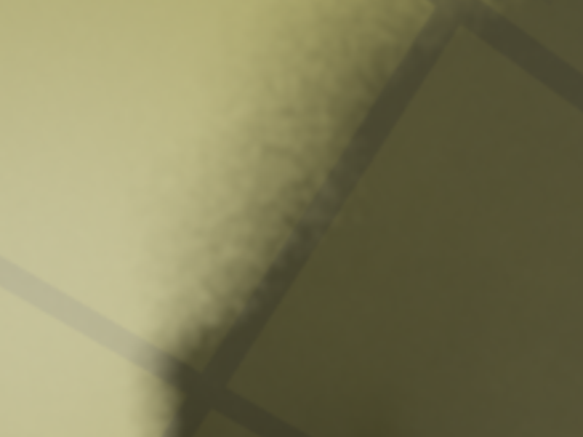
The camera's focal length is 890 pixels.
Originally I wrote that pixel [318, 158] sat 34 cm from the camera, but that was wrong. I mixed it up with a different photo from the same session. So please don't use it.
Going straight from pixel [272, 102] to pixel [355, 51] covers 1 cm.
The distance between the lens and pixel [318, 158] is 11 cm.
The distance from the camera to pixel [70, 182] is 11 cm.
